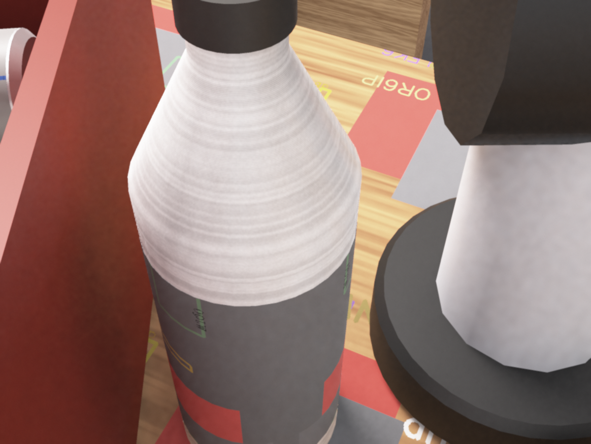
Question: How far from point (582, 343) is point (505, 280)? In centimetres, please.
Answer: 4.8cm

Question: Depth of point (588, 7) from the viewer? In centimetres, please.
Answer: 16.5cm

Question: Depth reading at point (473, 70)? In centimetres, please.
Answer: 20.2cm

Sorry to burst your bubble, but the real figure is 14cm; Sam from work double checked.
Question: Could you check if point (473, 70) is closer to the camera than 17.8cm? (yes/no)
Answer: yes

